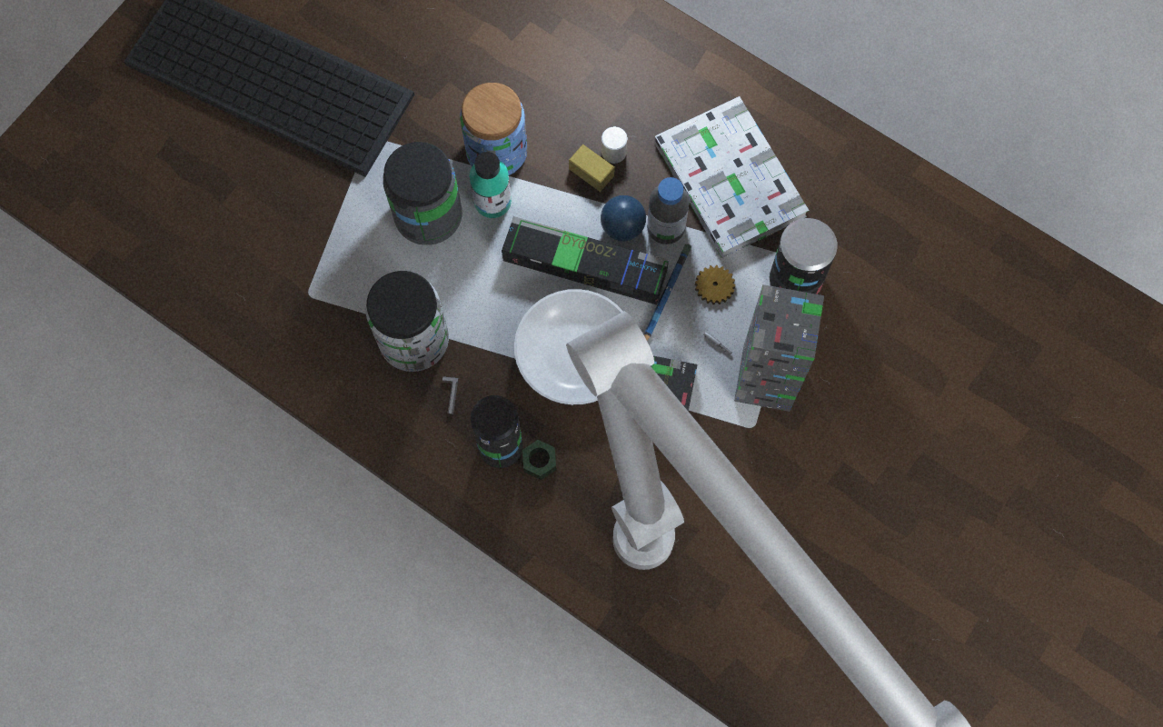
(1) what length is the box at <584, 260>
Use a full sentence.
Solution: The span of the box at <584, 260> along its longest direction is 0.2 m.
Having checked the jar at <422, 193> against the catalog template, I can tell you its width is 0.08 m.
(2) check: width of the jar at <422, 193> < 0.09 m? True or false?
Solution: true
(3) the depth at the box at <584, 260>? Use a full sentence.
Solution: The box at <584, 260> is at a depth of 1.74 m.
